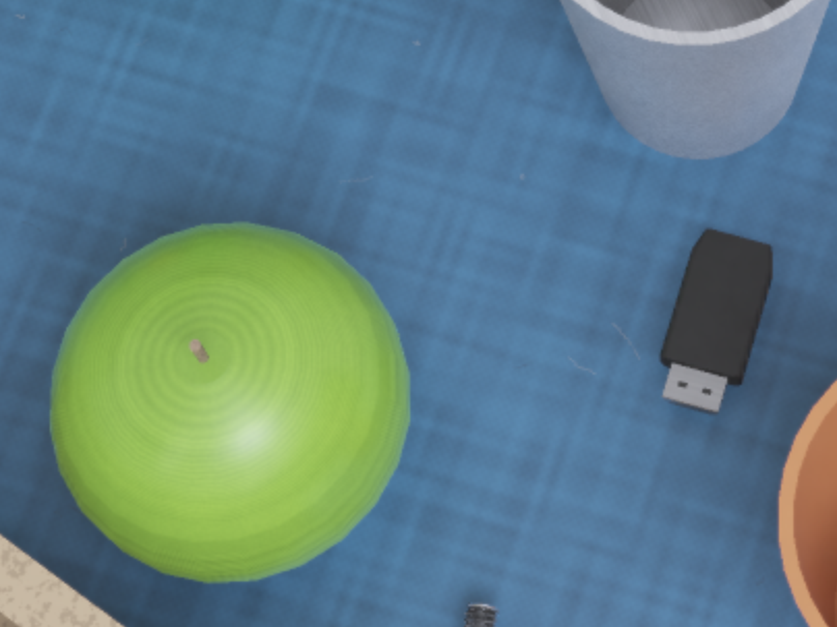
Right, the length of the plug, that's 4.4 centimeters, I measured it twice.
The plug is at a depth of 66.8 centimeters.
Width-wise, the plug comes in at 2 centimeters.
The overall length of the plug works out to 4.4 centimeters.
